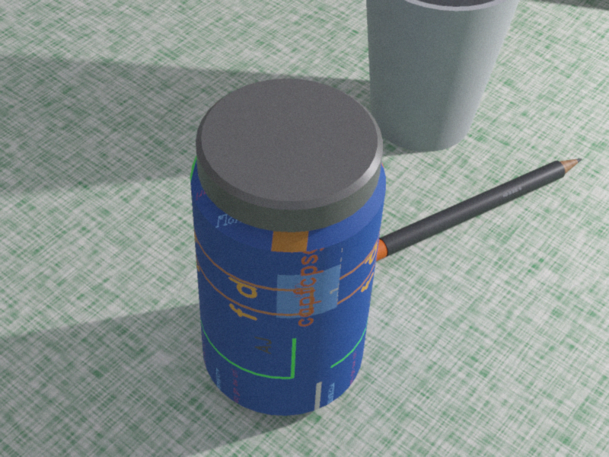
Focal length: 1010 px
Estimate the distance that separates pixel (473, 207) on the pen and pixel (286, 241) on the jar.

approximately 0.18 m

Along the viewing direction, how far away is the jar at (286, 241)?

approximately 0.339 m

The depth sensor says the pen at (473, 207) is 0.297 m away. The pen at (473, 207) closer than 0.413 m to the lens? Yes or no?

yes

